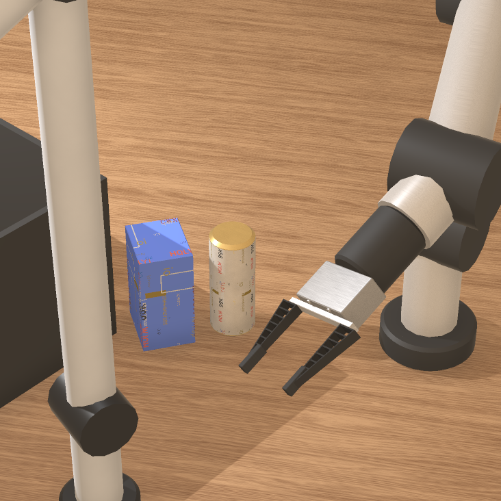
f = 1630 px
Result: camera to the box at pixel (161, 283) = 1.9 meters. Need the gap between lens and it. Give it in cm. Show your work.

Depth = 190.0 cm (from the question)
So the depth is 190.0 cm.
